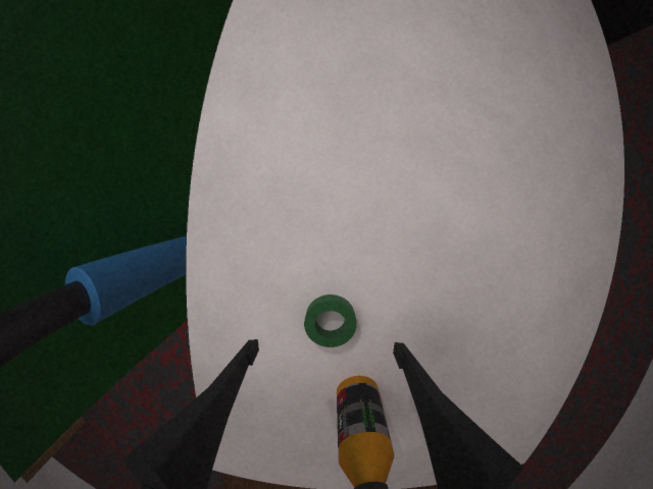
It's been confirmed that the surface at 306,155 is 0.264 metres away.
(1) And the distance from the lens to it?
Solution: 0.264 metres
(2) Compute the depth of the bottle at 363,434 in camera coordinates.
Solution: 0.204 metres
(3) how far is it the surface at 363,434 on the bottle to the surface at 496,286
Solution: 0.226 metres
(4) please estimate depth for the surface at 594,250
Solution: 0.274 metres
